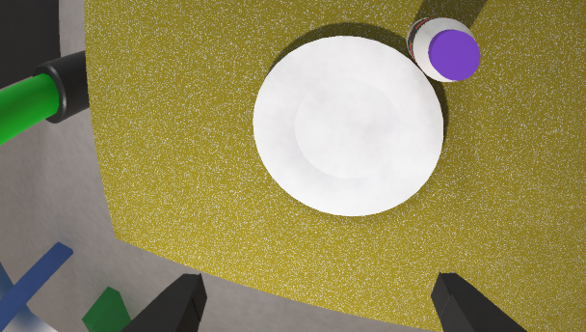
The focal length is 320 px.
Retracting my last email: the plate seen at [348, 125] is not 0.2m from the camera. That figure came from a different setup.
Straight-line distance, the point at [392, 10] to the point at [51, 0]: 1.75m.
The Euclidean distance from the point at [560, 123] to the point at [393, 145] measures 0.17m.
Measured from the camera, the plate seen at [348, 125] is 0.29m away.
